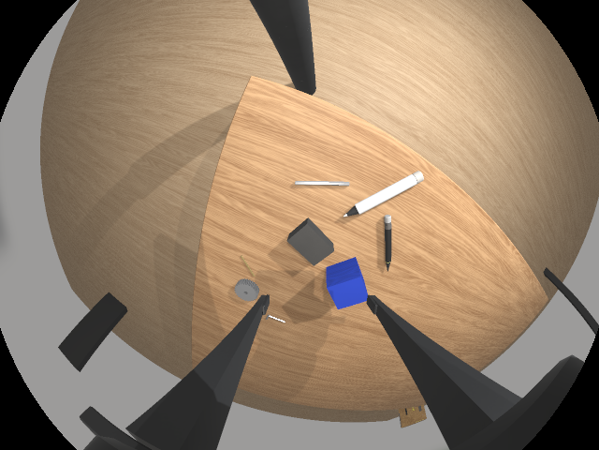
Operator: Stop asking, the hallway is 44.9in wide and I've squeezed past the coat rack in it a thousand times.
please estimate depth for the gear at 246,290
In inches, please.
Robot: 12.4in
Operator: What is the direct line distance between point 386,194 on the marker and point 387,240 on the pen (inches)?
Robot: 2.7in
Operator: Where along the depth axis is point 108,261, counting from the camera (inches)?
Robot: 55.2in
